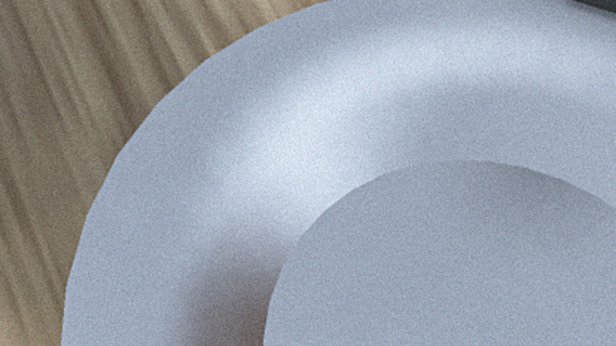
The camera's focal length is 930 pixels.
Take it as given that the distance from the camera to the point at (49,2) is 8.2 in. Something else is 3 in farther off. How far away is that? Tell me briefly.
It works out to 11.2 in.
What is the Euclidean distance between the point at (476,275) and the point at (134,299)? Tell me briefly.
Straight line: 2.6 in.
